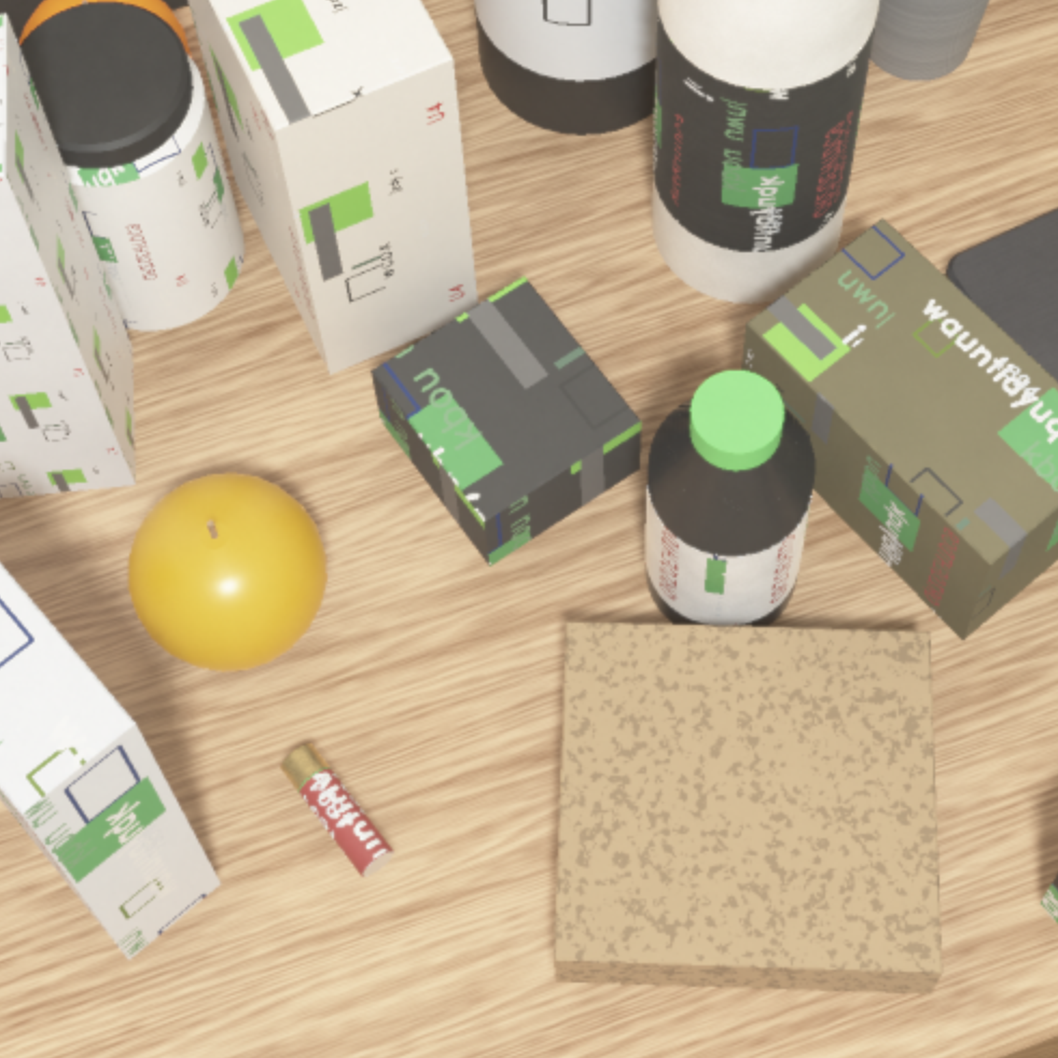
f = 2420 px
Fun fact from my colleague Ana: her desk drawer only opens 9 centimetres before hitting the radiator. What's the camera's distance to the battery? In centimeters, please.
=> 84.6
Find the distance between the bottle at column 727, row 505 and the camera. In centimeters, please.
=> 79.7
